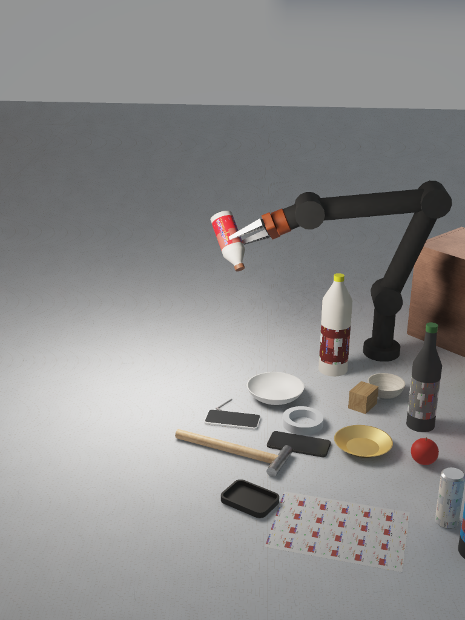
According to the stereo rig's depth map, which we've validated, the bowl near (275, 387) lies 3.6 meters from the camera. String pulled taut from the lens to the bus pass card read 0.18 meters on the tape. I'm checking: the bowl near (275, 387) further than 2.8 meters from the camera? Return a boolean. True
